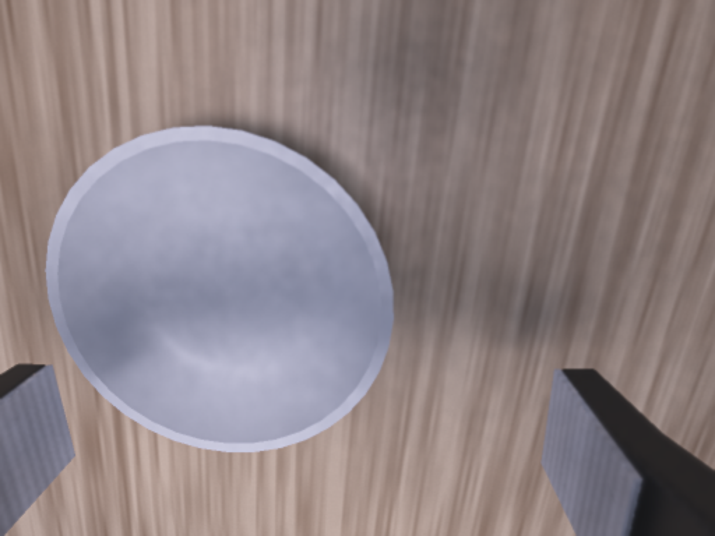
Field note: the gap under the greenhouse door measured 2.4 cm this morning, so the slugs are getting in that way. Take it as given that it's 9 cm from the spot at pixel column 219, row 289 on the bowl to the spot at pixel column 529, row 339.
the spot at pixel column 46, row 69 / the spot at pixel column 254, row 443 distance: 11.2 cm
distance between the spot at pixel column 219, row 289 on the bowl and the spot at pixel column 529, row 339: 9 cm
